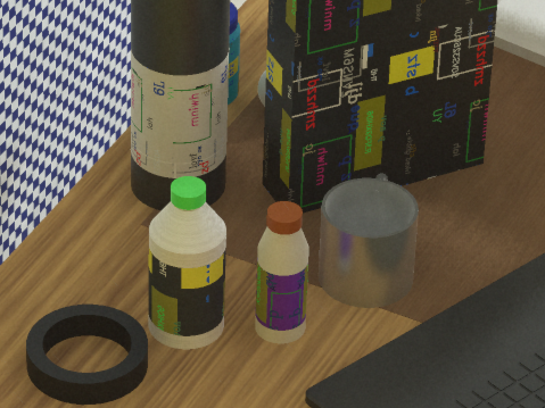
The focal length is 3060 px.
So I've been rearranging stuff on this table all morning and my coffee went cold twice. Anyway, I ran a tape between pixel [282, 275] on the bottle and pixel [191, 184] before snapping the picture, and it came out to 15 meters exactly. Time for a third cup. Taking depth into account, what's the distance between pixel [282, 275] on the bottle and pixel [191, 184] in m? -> It looks closer to 0.11 meters, so I'd double-check that 15 meters.
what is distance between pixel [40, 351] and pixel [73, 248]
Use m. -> 0.17 meters or so.
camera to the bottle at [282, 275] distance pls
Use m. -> It's about 2.61 meters away.
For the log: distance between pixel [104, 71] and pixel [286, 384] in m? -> approx 0.97 meters
